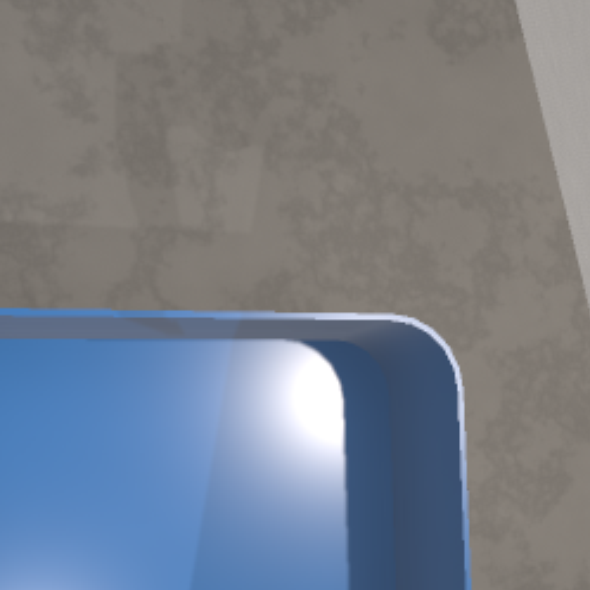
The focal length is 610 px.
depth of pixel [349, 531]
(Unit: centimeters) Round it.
33 centimetres

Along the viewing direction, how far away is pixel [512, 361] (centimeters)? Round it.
38 centimetres

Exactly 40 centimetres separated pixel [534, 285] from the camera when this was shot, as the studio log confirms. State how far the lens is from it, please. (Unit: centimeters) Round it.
40 centimetres

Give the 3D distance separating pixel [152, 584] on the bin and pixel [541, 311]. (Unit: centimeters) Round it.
28 centimetres

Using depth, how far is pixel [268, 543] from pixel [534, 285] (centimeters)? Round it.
23 centimetres

